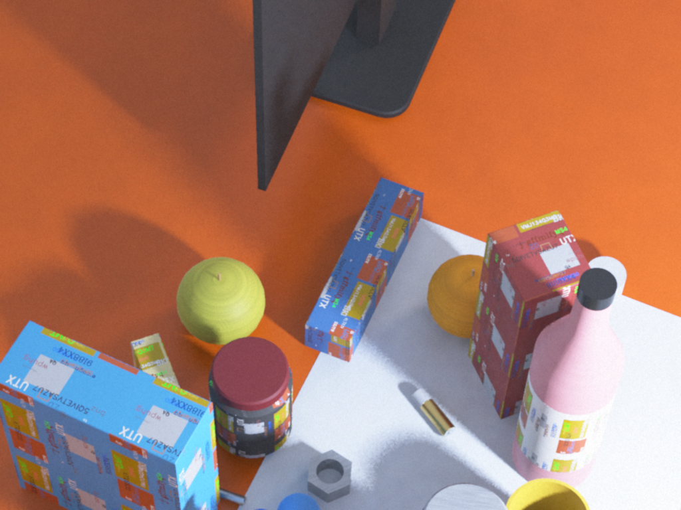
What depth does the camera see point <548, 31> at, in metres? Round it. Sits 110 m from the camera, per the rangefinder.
I think there's been a mix-up: it looks like 2 m, not 110 m.

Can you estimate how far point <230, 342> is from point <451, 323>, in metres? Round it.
That's roughly 0.2 m.

